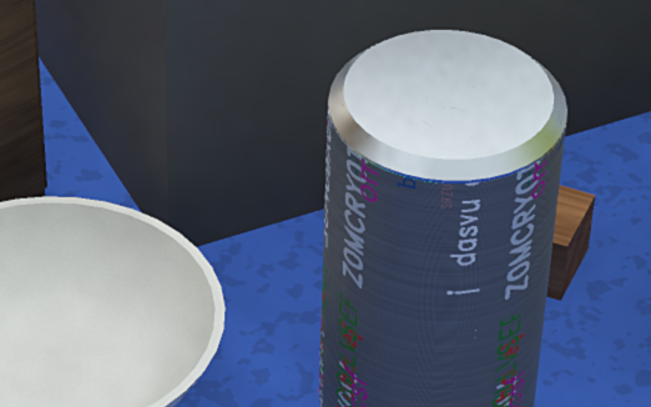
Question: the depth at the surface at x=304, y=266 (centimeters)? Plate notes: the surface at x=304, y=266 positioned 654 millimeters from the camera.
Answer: 65.4

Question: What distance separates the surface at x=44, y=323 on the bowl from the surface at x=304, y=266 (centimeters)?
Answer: 7.1

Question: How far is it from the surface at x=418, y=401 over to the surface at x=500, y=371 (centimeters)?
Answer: 2

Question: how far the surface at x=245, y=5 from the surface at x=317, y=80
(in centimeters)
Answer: 3.6

